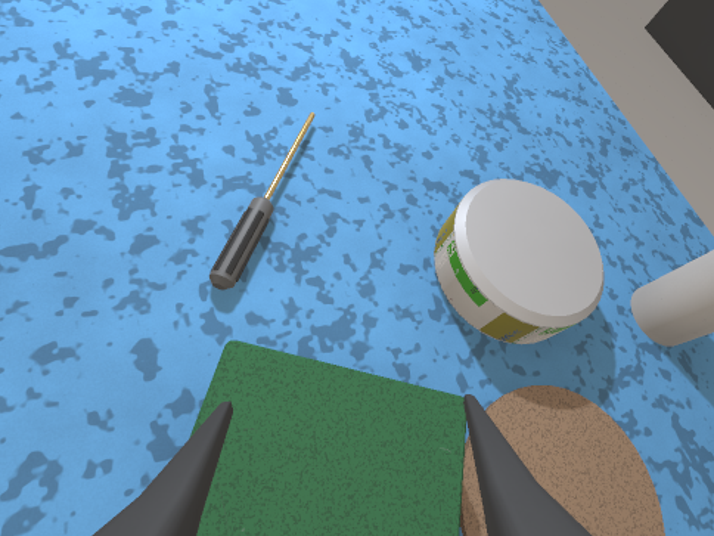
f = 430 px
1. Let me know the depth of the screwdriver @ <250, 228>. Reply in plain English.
It's about 0.202 m away.
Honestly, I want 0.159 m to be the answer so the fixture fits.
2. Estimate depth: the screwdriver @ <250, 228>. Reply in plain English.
About 0.202 m.
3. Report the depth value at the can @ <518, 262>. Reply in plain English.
It's 0.199 m away.
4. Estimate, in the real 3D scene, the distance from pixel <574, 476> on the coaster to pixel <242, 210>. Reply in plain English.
Roughly 0.2 m.
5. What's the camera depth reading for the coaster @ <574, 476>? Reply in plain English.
That's 0.192 m.
